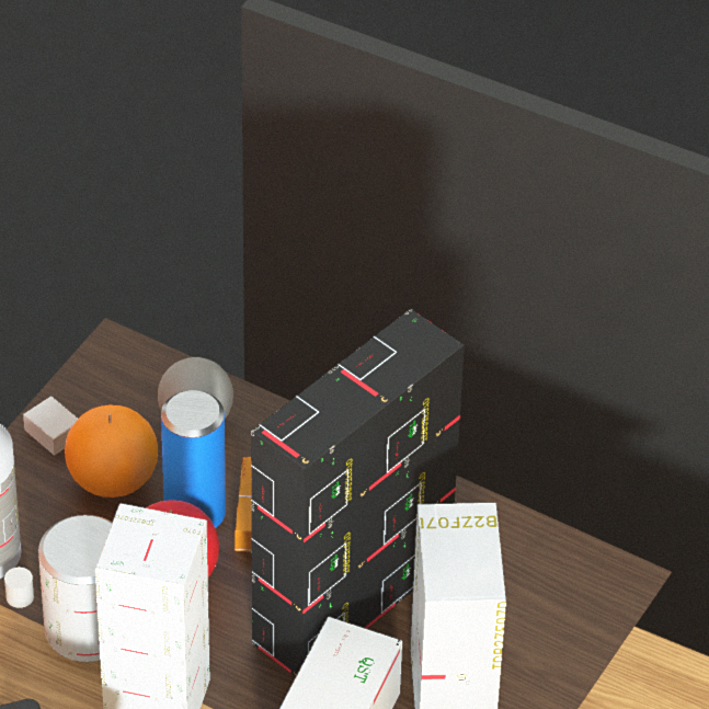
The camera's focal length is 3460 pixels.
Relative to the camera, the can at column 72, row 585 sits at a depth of 2.8 m.
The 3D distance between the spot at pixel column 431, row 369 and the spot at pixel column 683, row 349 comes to 0.5 m.
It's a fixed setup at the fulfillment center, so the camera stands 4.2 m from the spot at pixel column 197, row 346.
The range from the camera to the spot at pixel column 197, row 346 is 4.2 m.
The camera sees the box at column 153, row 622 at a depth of 2.7 m.
